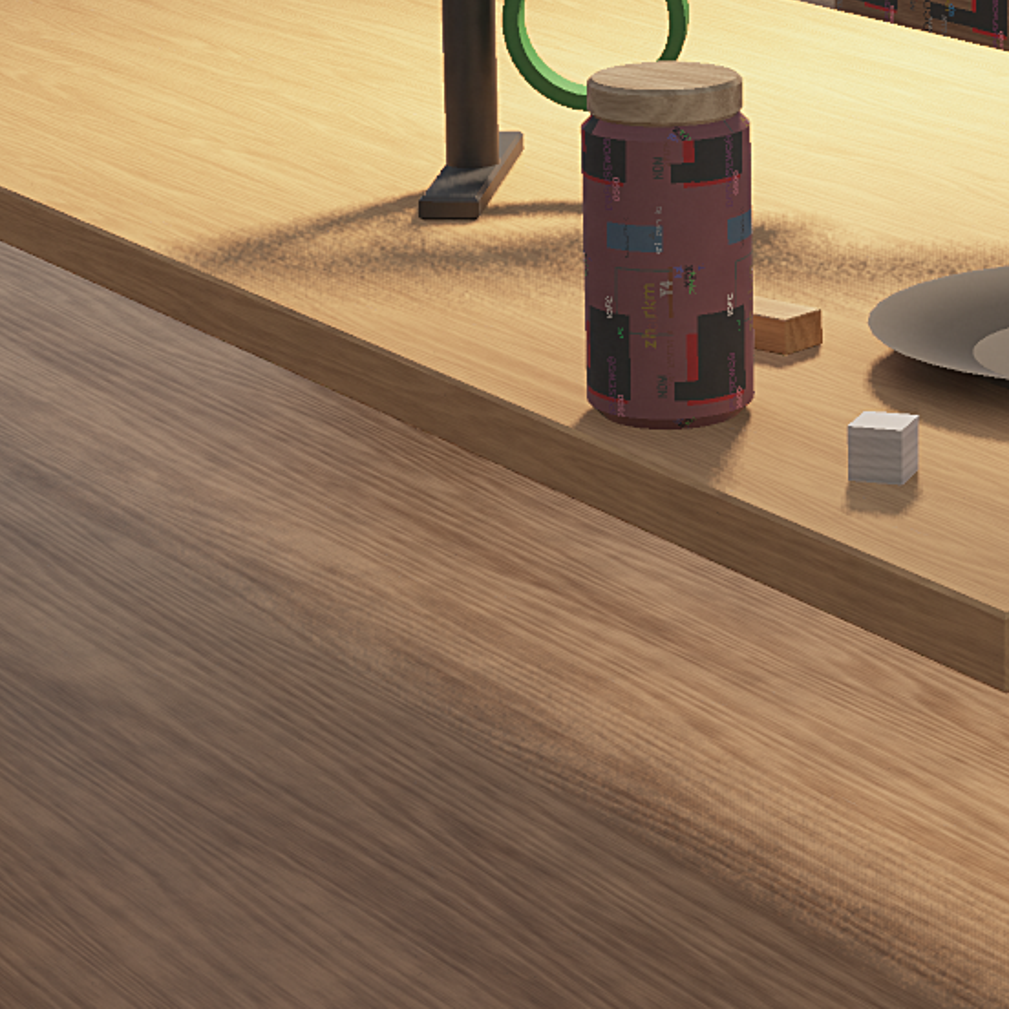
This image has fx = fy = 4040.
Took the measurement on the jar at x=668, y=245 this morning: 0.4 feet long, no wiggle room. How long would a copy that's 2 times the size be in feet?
0.8 feet
